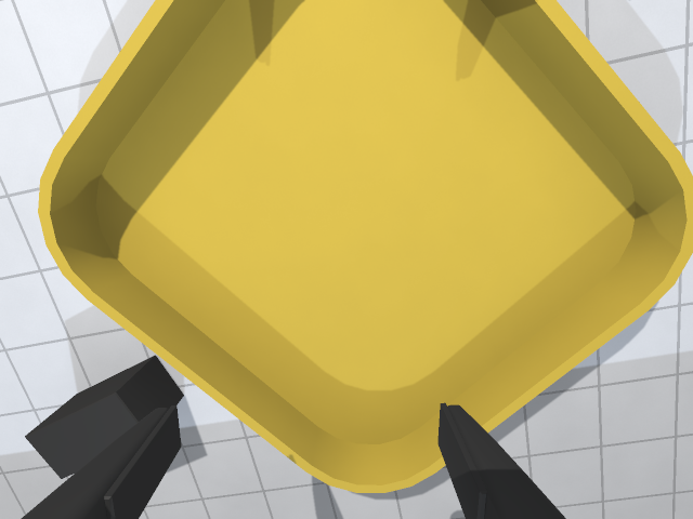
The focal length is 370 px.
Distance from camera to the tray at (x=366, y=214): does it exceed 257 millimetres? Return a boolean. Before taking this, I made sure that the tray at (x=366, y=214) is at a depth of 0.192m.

false

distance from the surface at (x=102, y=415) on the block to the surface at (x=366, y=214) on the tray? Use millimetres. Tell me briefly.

I get 172 millimetres.

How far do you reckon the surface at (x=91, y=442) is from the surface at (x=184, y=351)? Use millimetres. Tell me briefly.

It comes to 70 millimetres.

